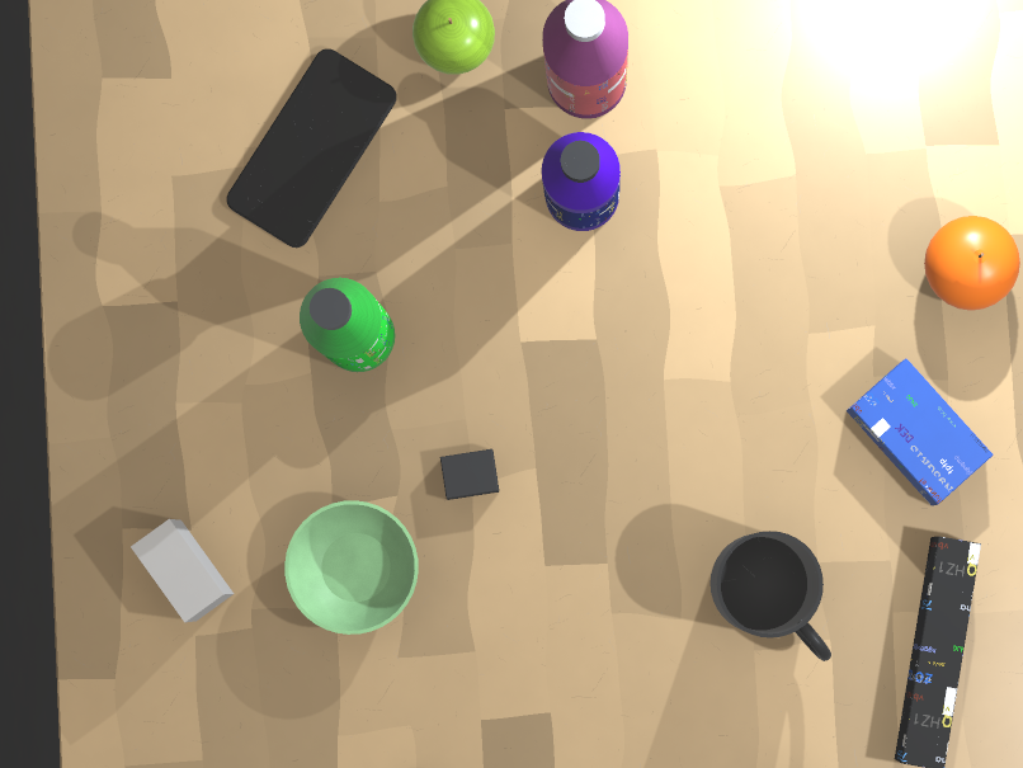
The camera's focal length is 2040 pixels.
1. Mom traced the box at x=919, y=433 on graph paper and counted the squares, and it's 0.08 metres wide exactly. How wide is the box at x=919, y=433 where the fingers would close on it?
0.08 metres
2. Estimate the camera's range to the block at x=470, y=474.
2.04 metres
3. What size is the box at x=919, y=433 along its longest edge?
0.13 metres
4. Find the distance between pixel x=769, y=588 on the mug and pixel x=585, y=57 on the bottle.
0.56 metres
